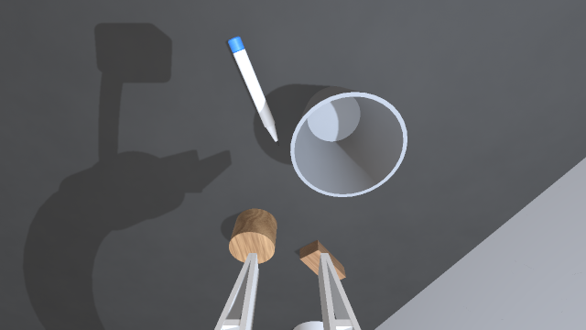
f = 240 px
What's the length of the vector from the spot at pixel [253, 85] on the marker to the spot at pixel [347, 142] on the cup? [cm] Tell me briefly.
About 11.4 cm, straight-line.
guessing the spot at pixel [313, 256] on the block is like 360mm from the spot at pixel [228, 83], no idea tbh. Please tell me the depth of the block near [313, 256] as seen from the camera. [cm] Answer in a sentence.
I'd say 33.9 cm.
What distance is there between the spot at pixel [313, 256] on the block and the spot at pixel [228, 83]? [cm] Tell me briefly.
Looks like 25.1 cm.
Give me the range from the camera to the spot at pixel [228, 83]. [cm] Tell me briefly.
24.2 cm, roughly.
